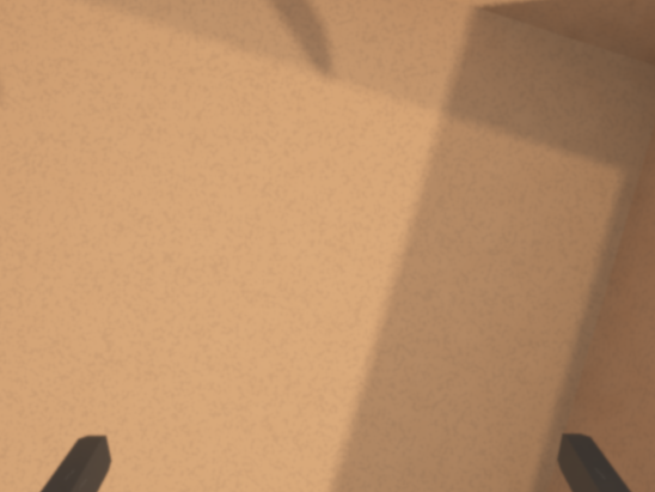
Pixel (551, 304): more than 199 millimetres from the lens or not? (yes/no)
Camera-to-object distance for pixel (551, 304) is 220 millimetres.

Yes

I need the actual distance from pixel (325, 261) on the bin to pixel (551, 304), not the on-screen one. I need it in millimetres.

93

